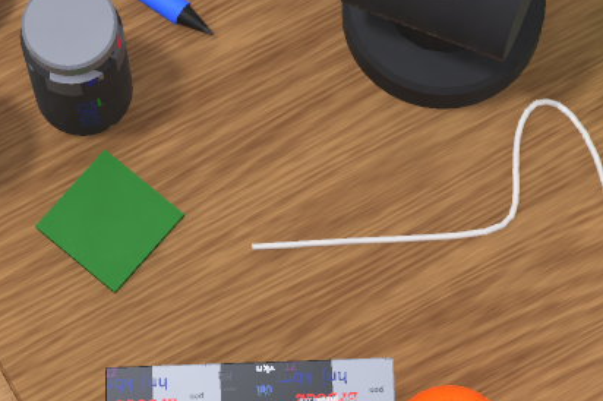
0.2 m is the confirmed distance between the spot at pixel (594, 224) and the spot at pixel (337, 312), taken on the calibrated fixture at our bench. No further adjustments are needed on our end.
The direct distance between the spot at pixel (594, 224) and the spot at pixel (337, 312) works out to 0.2 m.
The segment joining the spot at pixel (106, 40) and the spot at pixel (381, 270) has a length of 0.3 m.
